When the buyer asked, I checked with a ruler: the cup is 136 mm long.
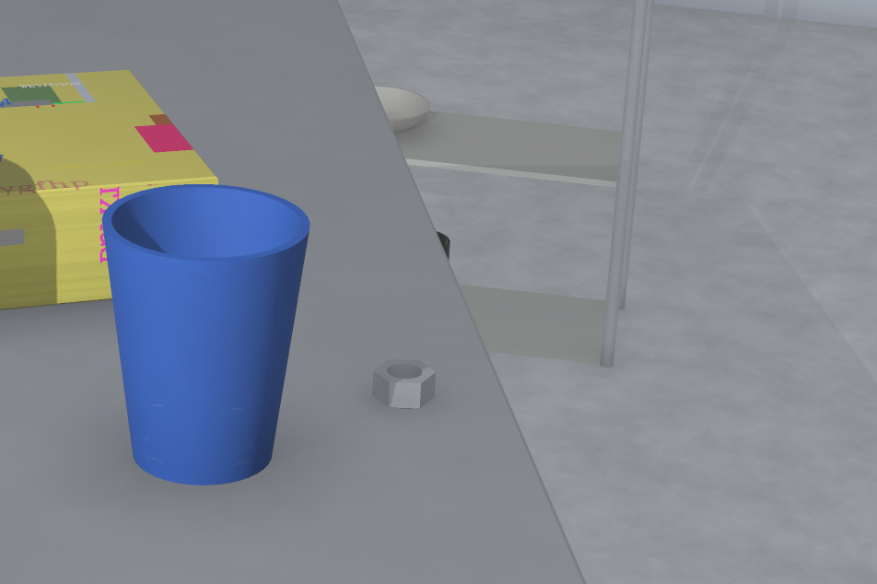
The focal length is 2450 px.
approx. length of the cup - 136 mm.
